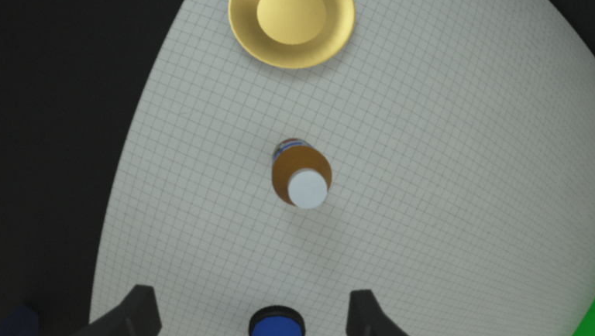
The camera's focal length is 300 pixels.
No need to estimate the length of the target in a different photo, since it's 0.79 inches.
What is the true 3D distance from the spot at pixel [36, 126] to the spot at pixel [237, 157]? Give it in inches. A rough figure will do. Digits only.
46
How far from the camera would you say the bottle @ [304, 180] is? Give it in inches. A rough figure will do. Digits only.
9
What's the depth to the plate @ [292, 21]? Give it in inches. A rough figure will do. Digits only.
14
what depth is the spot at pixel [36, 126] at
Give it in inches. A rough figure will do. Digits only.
36
